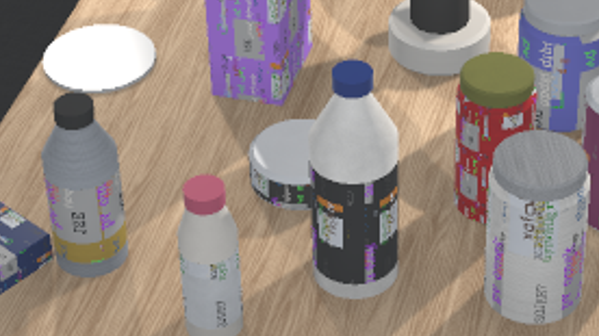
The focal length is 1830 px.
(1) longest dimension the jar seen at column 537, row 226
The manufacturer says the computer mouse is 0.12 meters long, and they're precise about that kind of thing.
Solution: Approx. 0.15 meters.
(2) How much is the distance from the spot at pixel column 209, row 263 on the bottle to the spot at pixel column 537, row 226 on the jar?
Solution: Approx. 0.24 meters.
